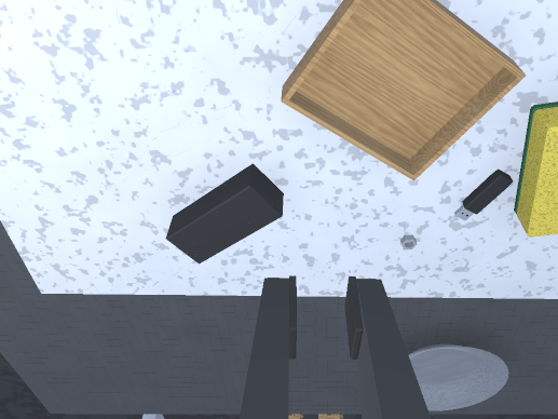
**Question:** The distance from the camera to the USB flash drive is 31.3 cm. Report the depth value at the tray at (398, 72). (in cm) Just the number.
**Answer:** 32.5

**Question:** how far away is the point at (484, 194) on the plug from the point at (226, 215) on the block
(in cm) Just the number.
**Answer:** 21.7

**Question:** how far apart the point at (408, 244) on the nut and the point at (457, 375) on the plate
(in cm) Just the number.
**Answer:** 25.1

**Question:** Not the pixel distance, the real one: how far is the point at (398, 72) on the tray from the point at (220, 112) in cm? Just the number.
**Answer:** 13.6

